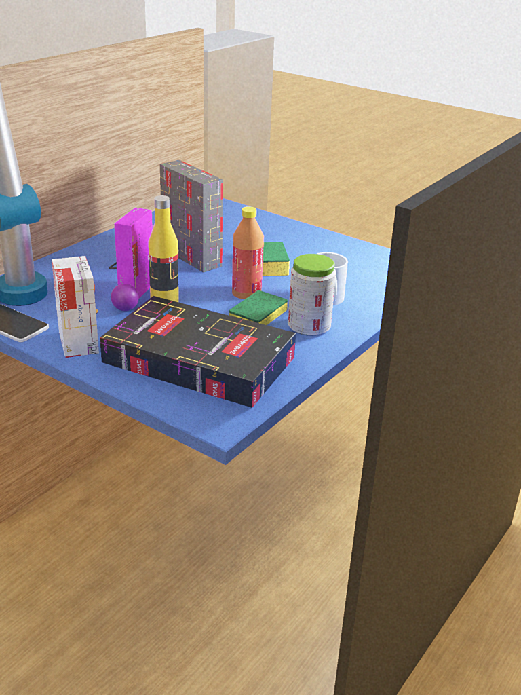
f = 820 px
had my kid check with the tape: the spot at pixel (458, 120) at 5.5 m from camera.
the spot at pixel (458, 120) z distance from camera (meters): 5.5
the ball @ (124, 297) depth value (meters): 1.7
